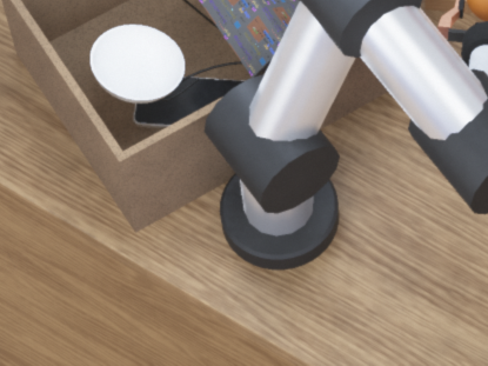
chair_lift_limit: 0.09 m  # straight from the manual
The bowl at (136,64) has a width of 0.11 m.
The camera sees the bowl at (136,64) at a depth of 2.89 m.
